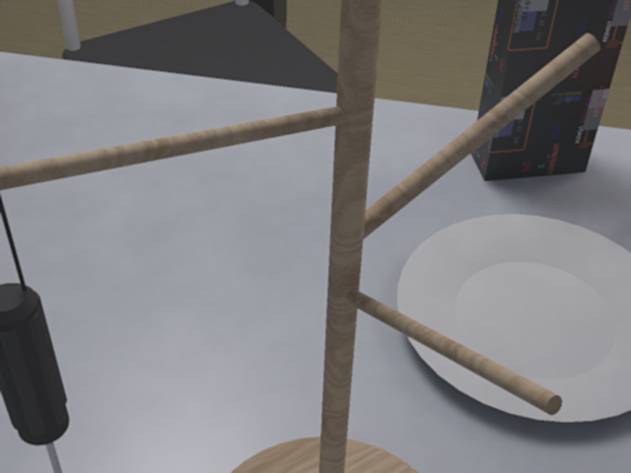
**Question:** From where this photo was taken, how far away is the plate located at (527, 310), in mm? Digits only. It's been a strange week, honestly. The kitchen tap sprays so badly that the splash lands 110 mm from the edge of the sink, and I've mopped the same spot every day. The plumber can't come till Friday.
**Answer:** 663

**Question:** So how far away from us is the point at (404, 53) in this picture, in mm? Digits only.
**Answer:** 2673

